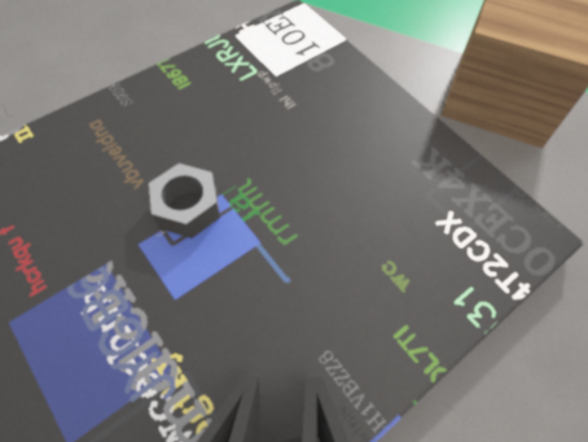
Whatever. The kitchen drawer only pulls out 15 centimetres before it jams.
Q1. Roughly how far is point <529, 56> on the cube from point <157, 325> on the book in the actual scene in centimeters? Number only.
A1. 14.6

